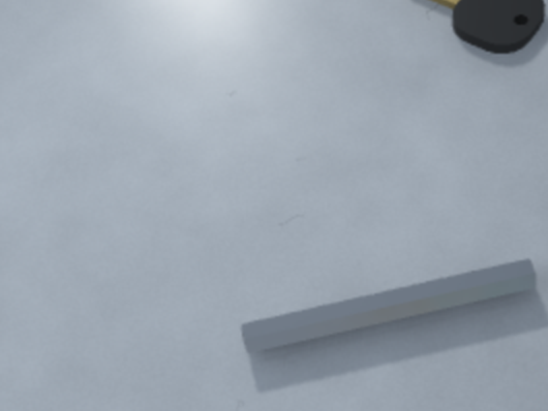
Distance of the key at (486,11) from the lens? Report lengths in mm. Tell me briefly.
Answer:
The camera is 242 mm from the key at (486,11).
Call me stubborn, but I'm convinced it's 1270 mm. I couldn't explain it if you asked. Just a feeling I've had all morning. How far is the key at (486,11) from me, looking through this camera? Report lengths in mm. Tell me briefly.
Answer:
Around 242 mm.
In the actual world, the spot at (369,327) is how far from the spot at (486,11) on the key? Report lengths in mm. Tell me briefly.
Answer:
My estimate is 102 mm.
